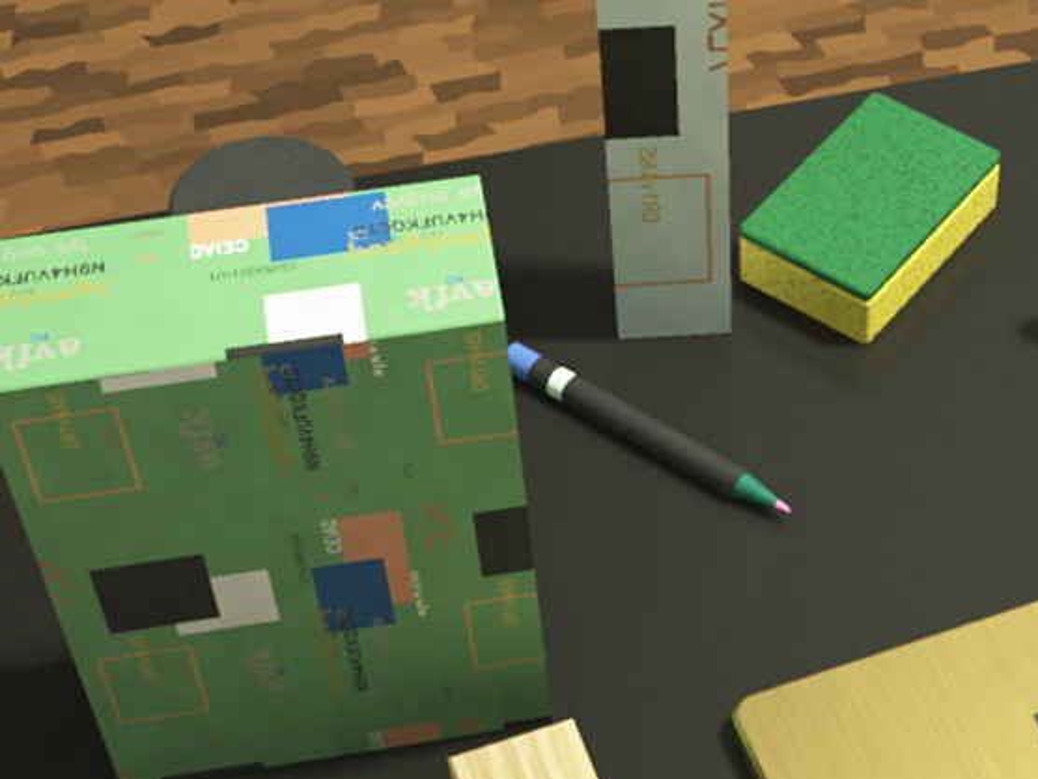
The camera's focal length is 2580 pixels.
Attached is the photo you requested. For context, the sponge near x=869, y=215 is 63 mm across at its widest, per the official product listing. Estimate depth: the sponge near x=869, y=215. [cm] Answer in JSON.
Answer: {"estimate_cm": 93.9}
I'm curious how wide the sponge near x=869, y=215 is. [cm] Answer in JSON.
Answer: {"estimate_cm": 6.3}
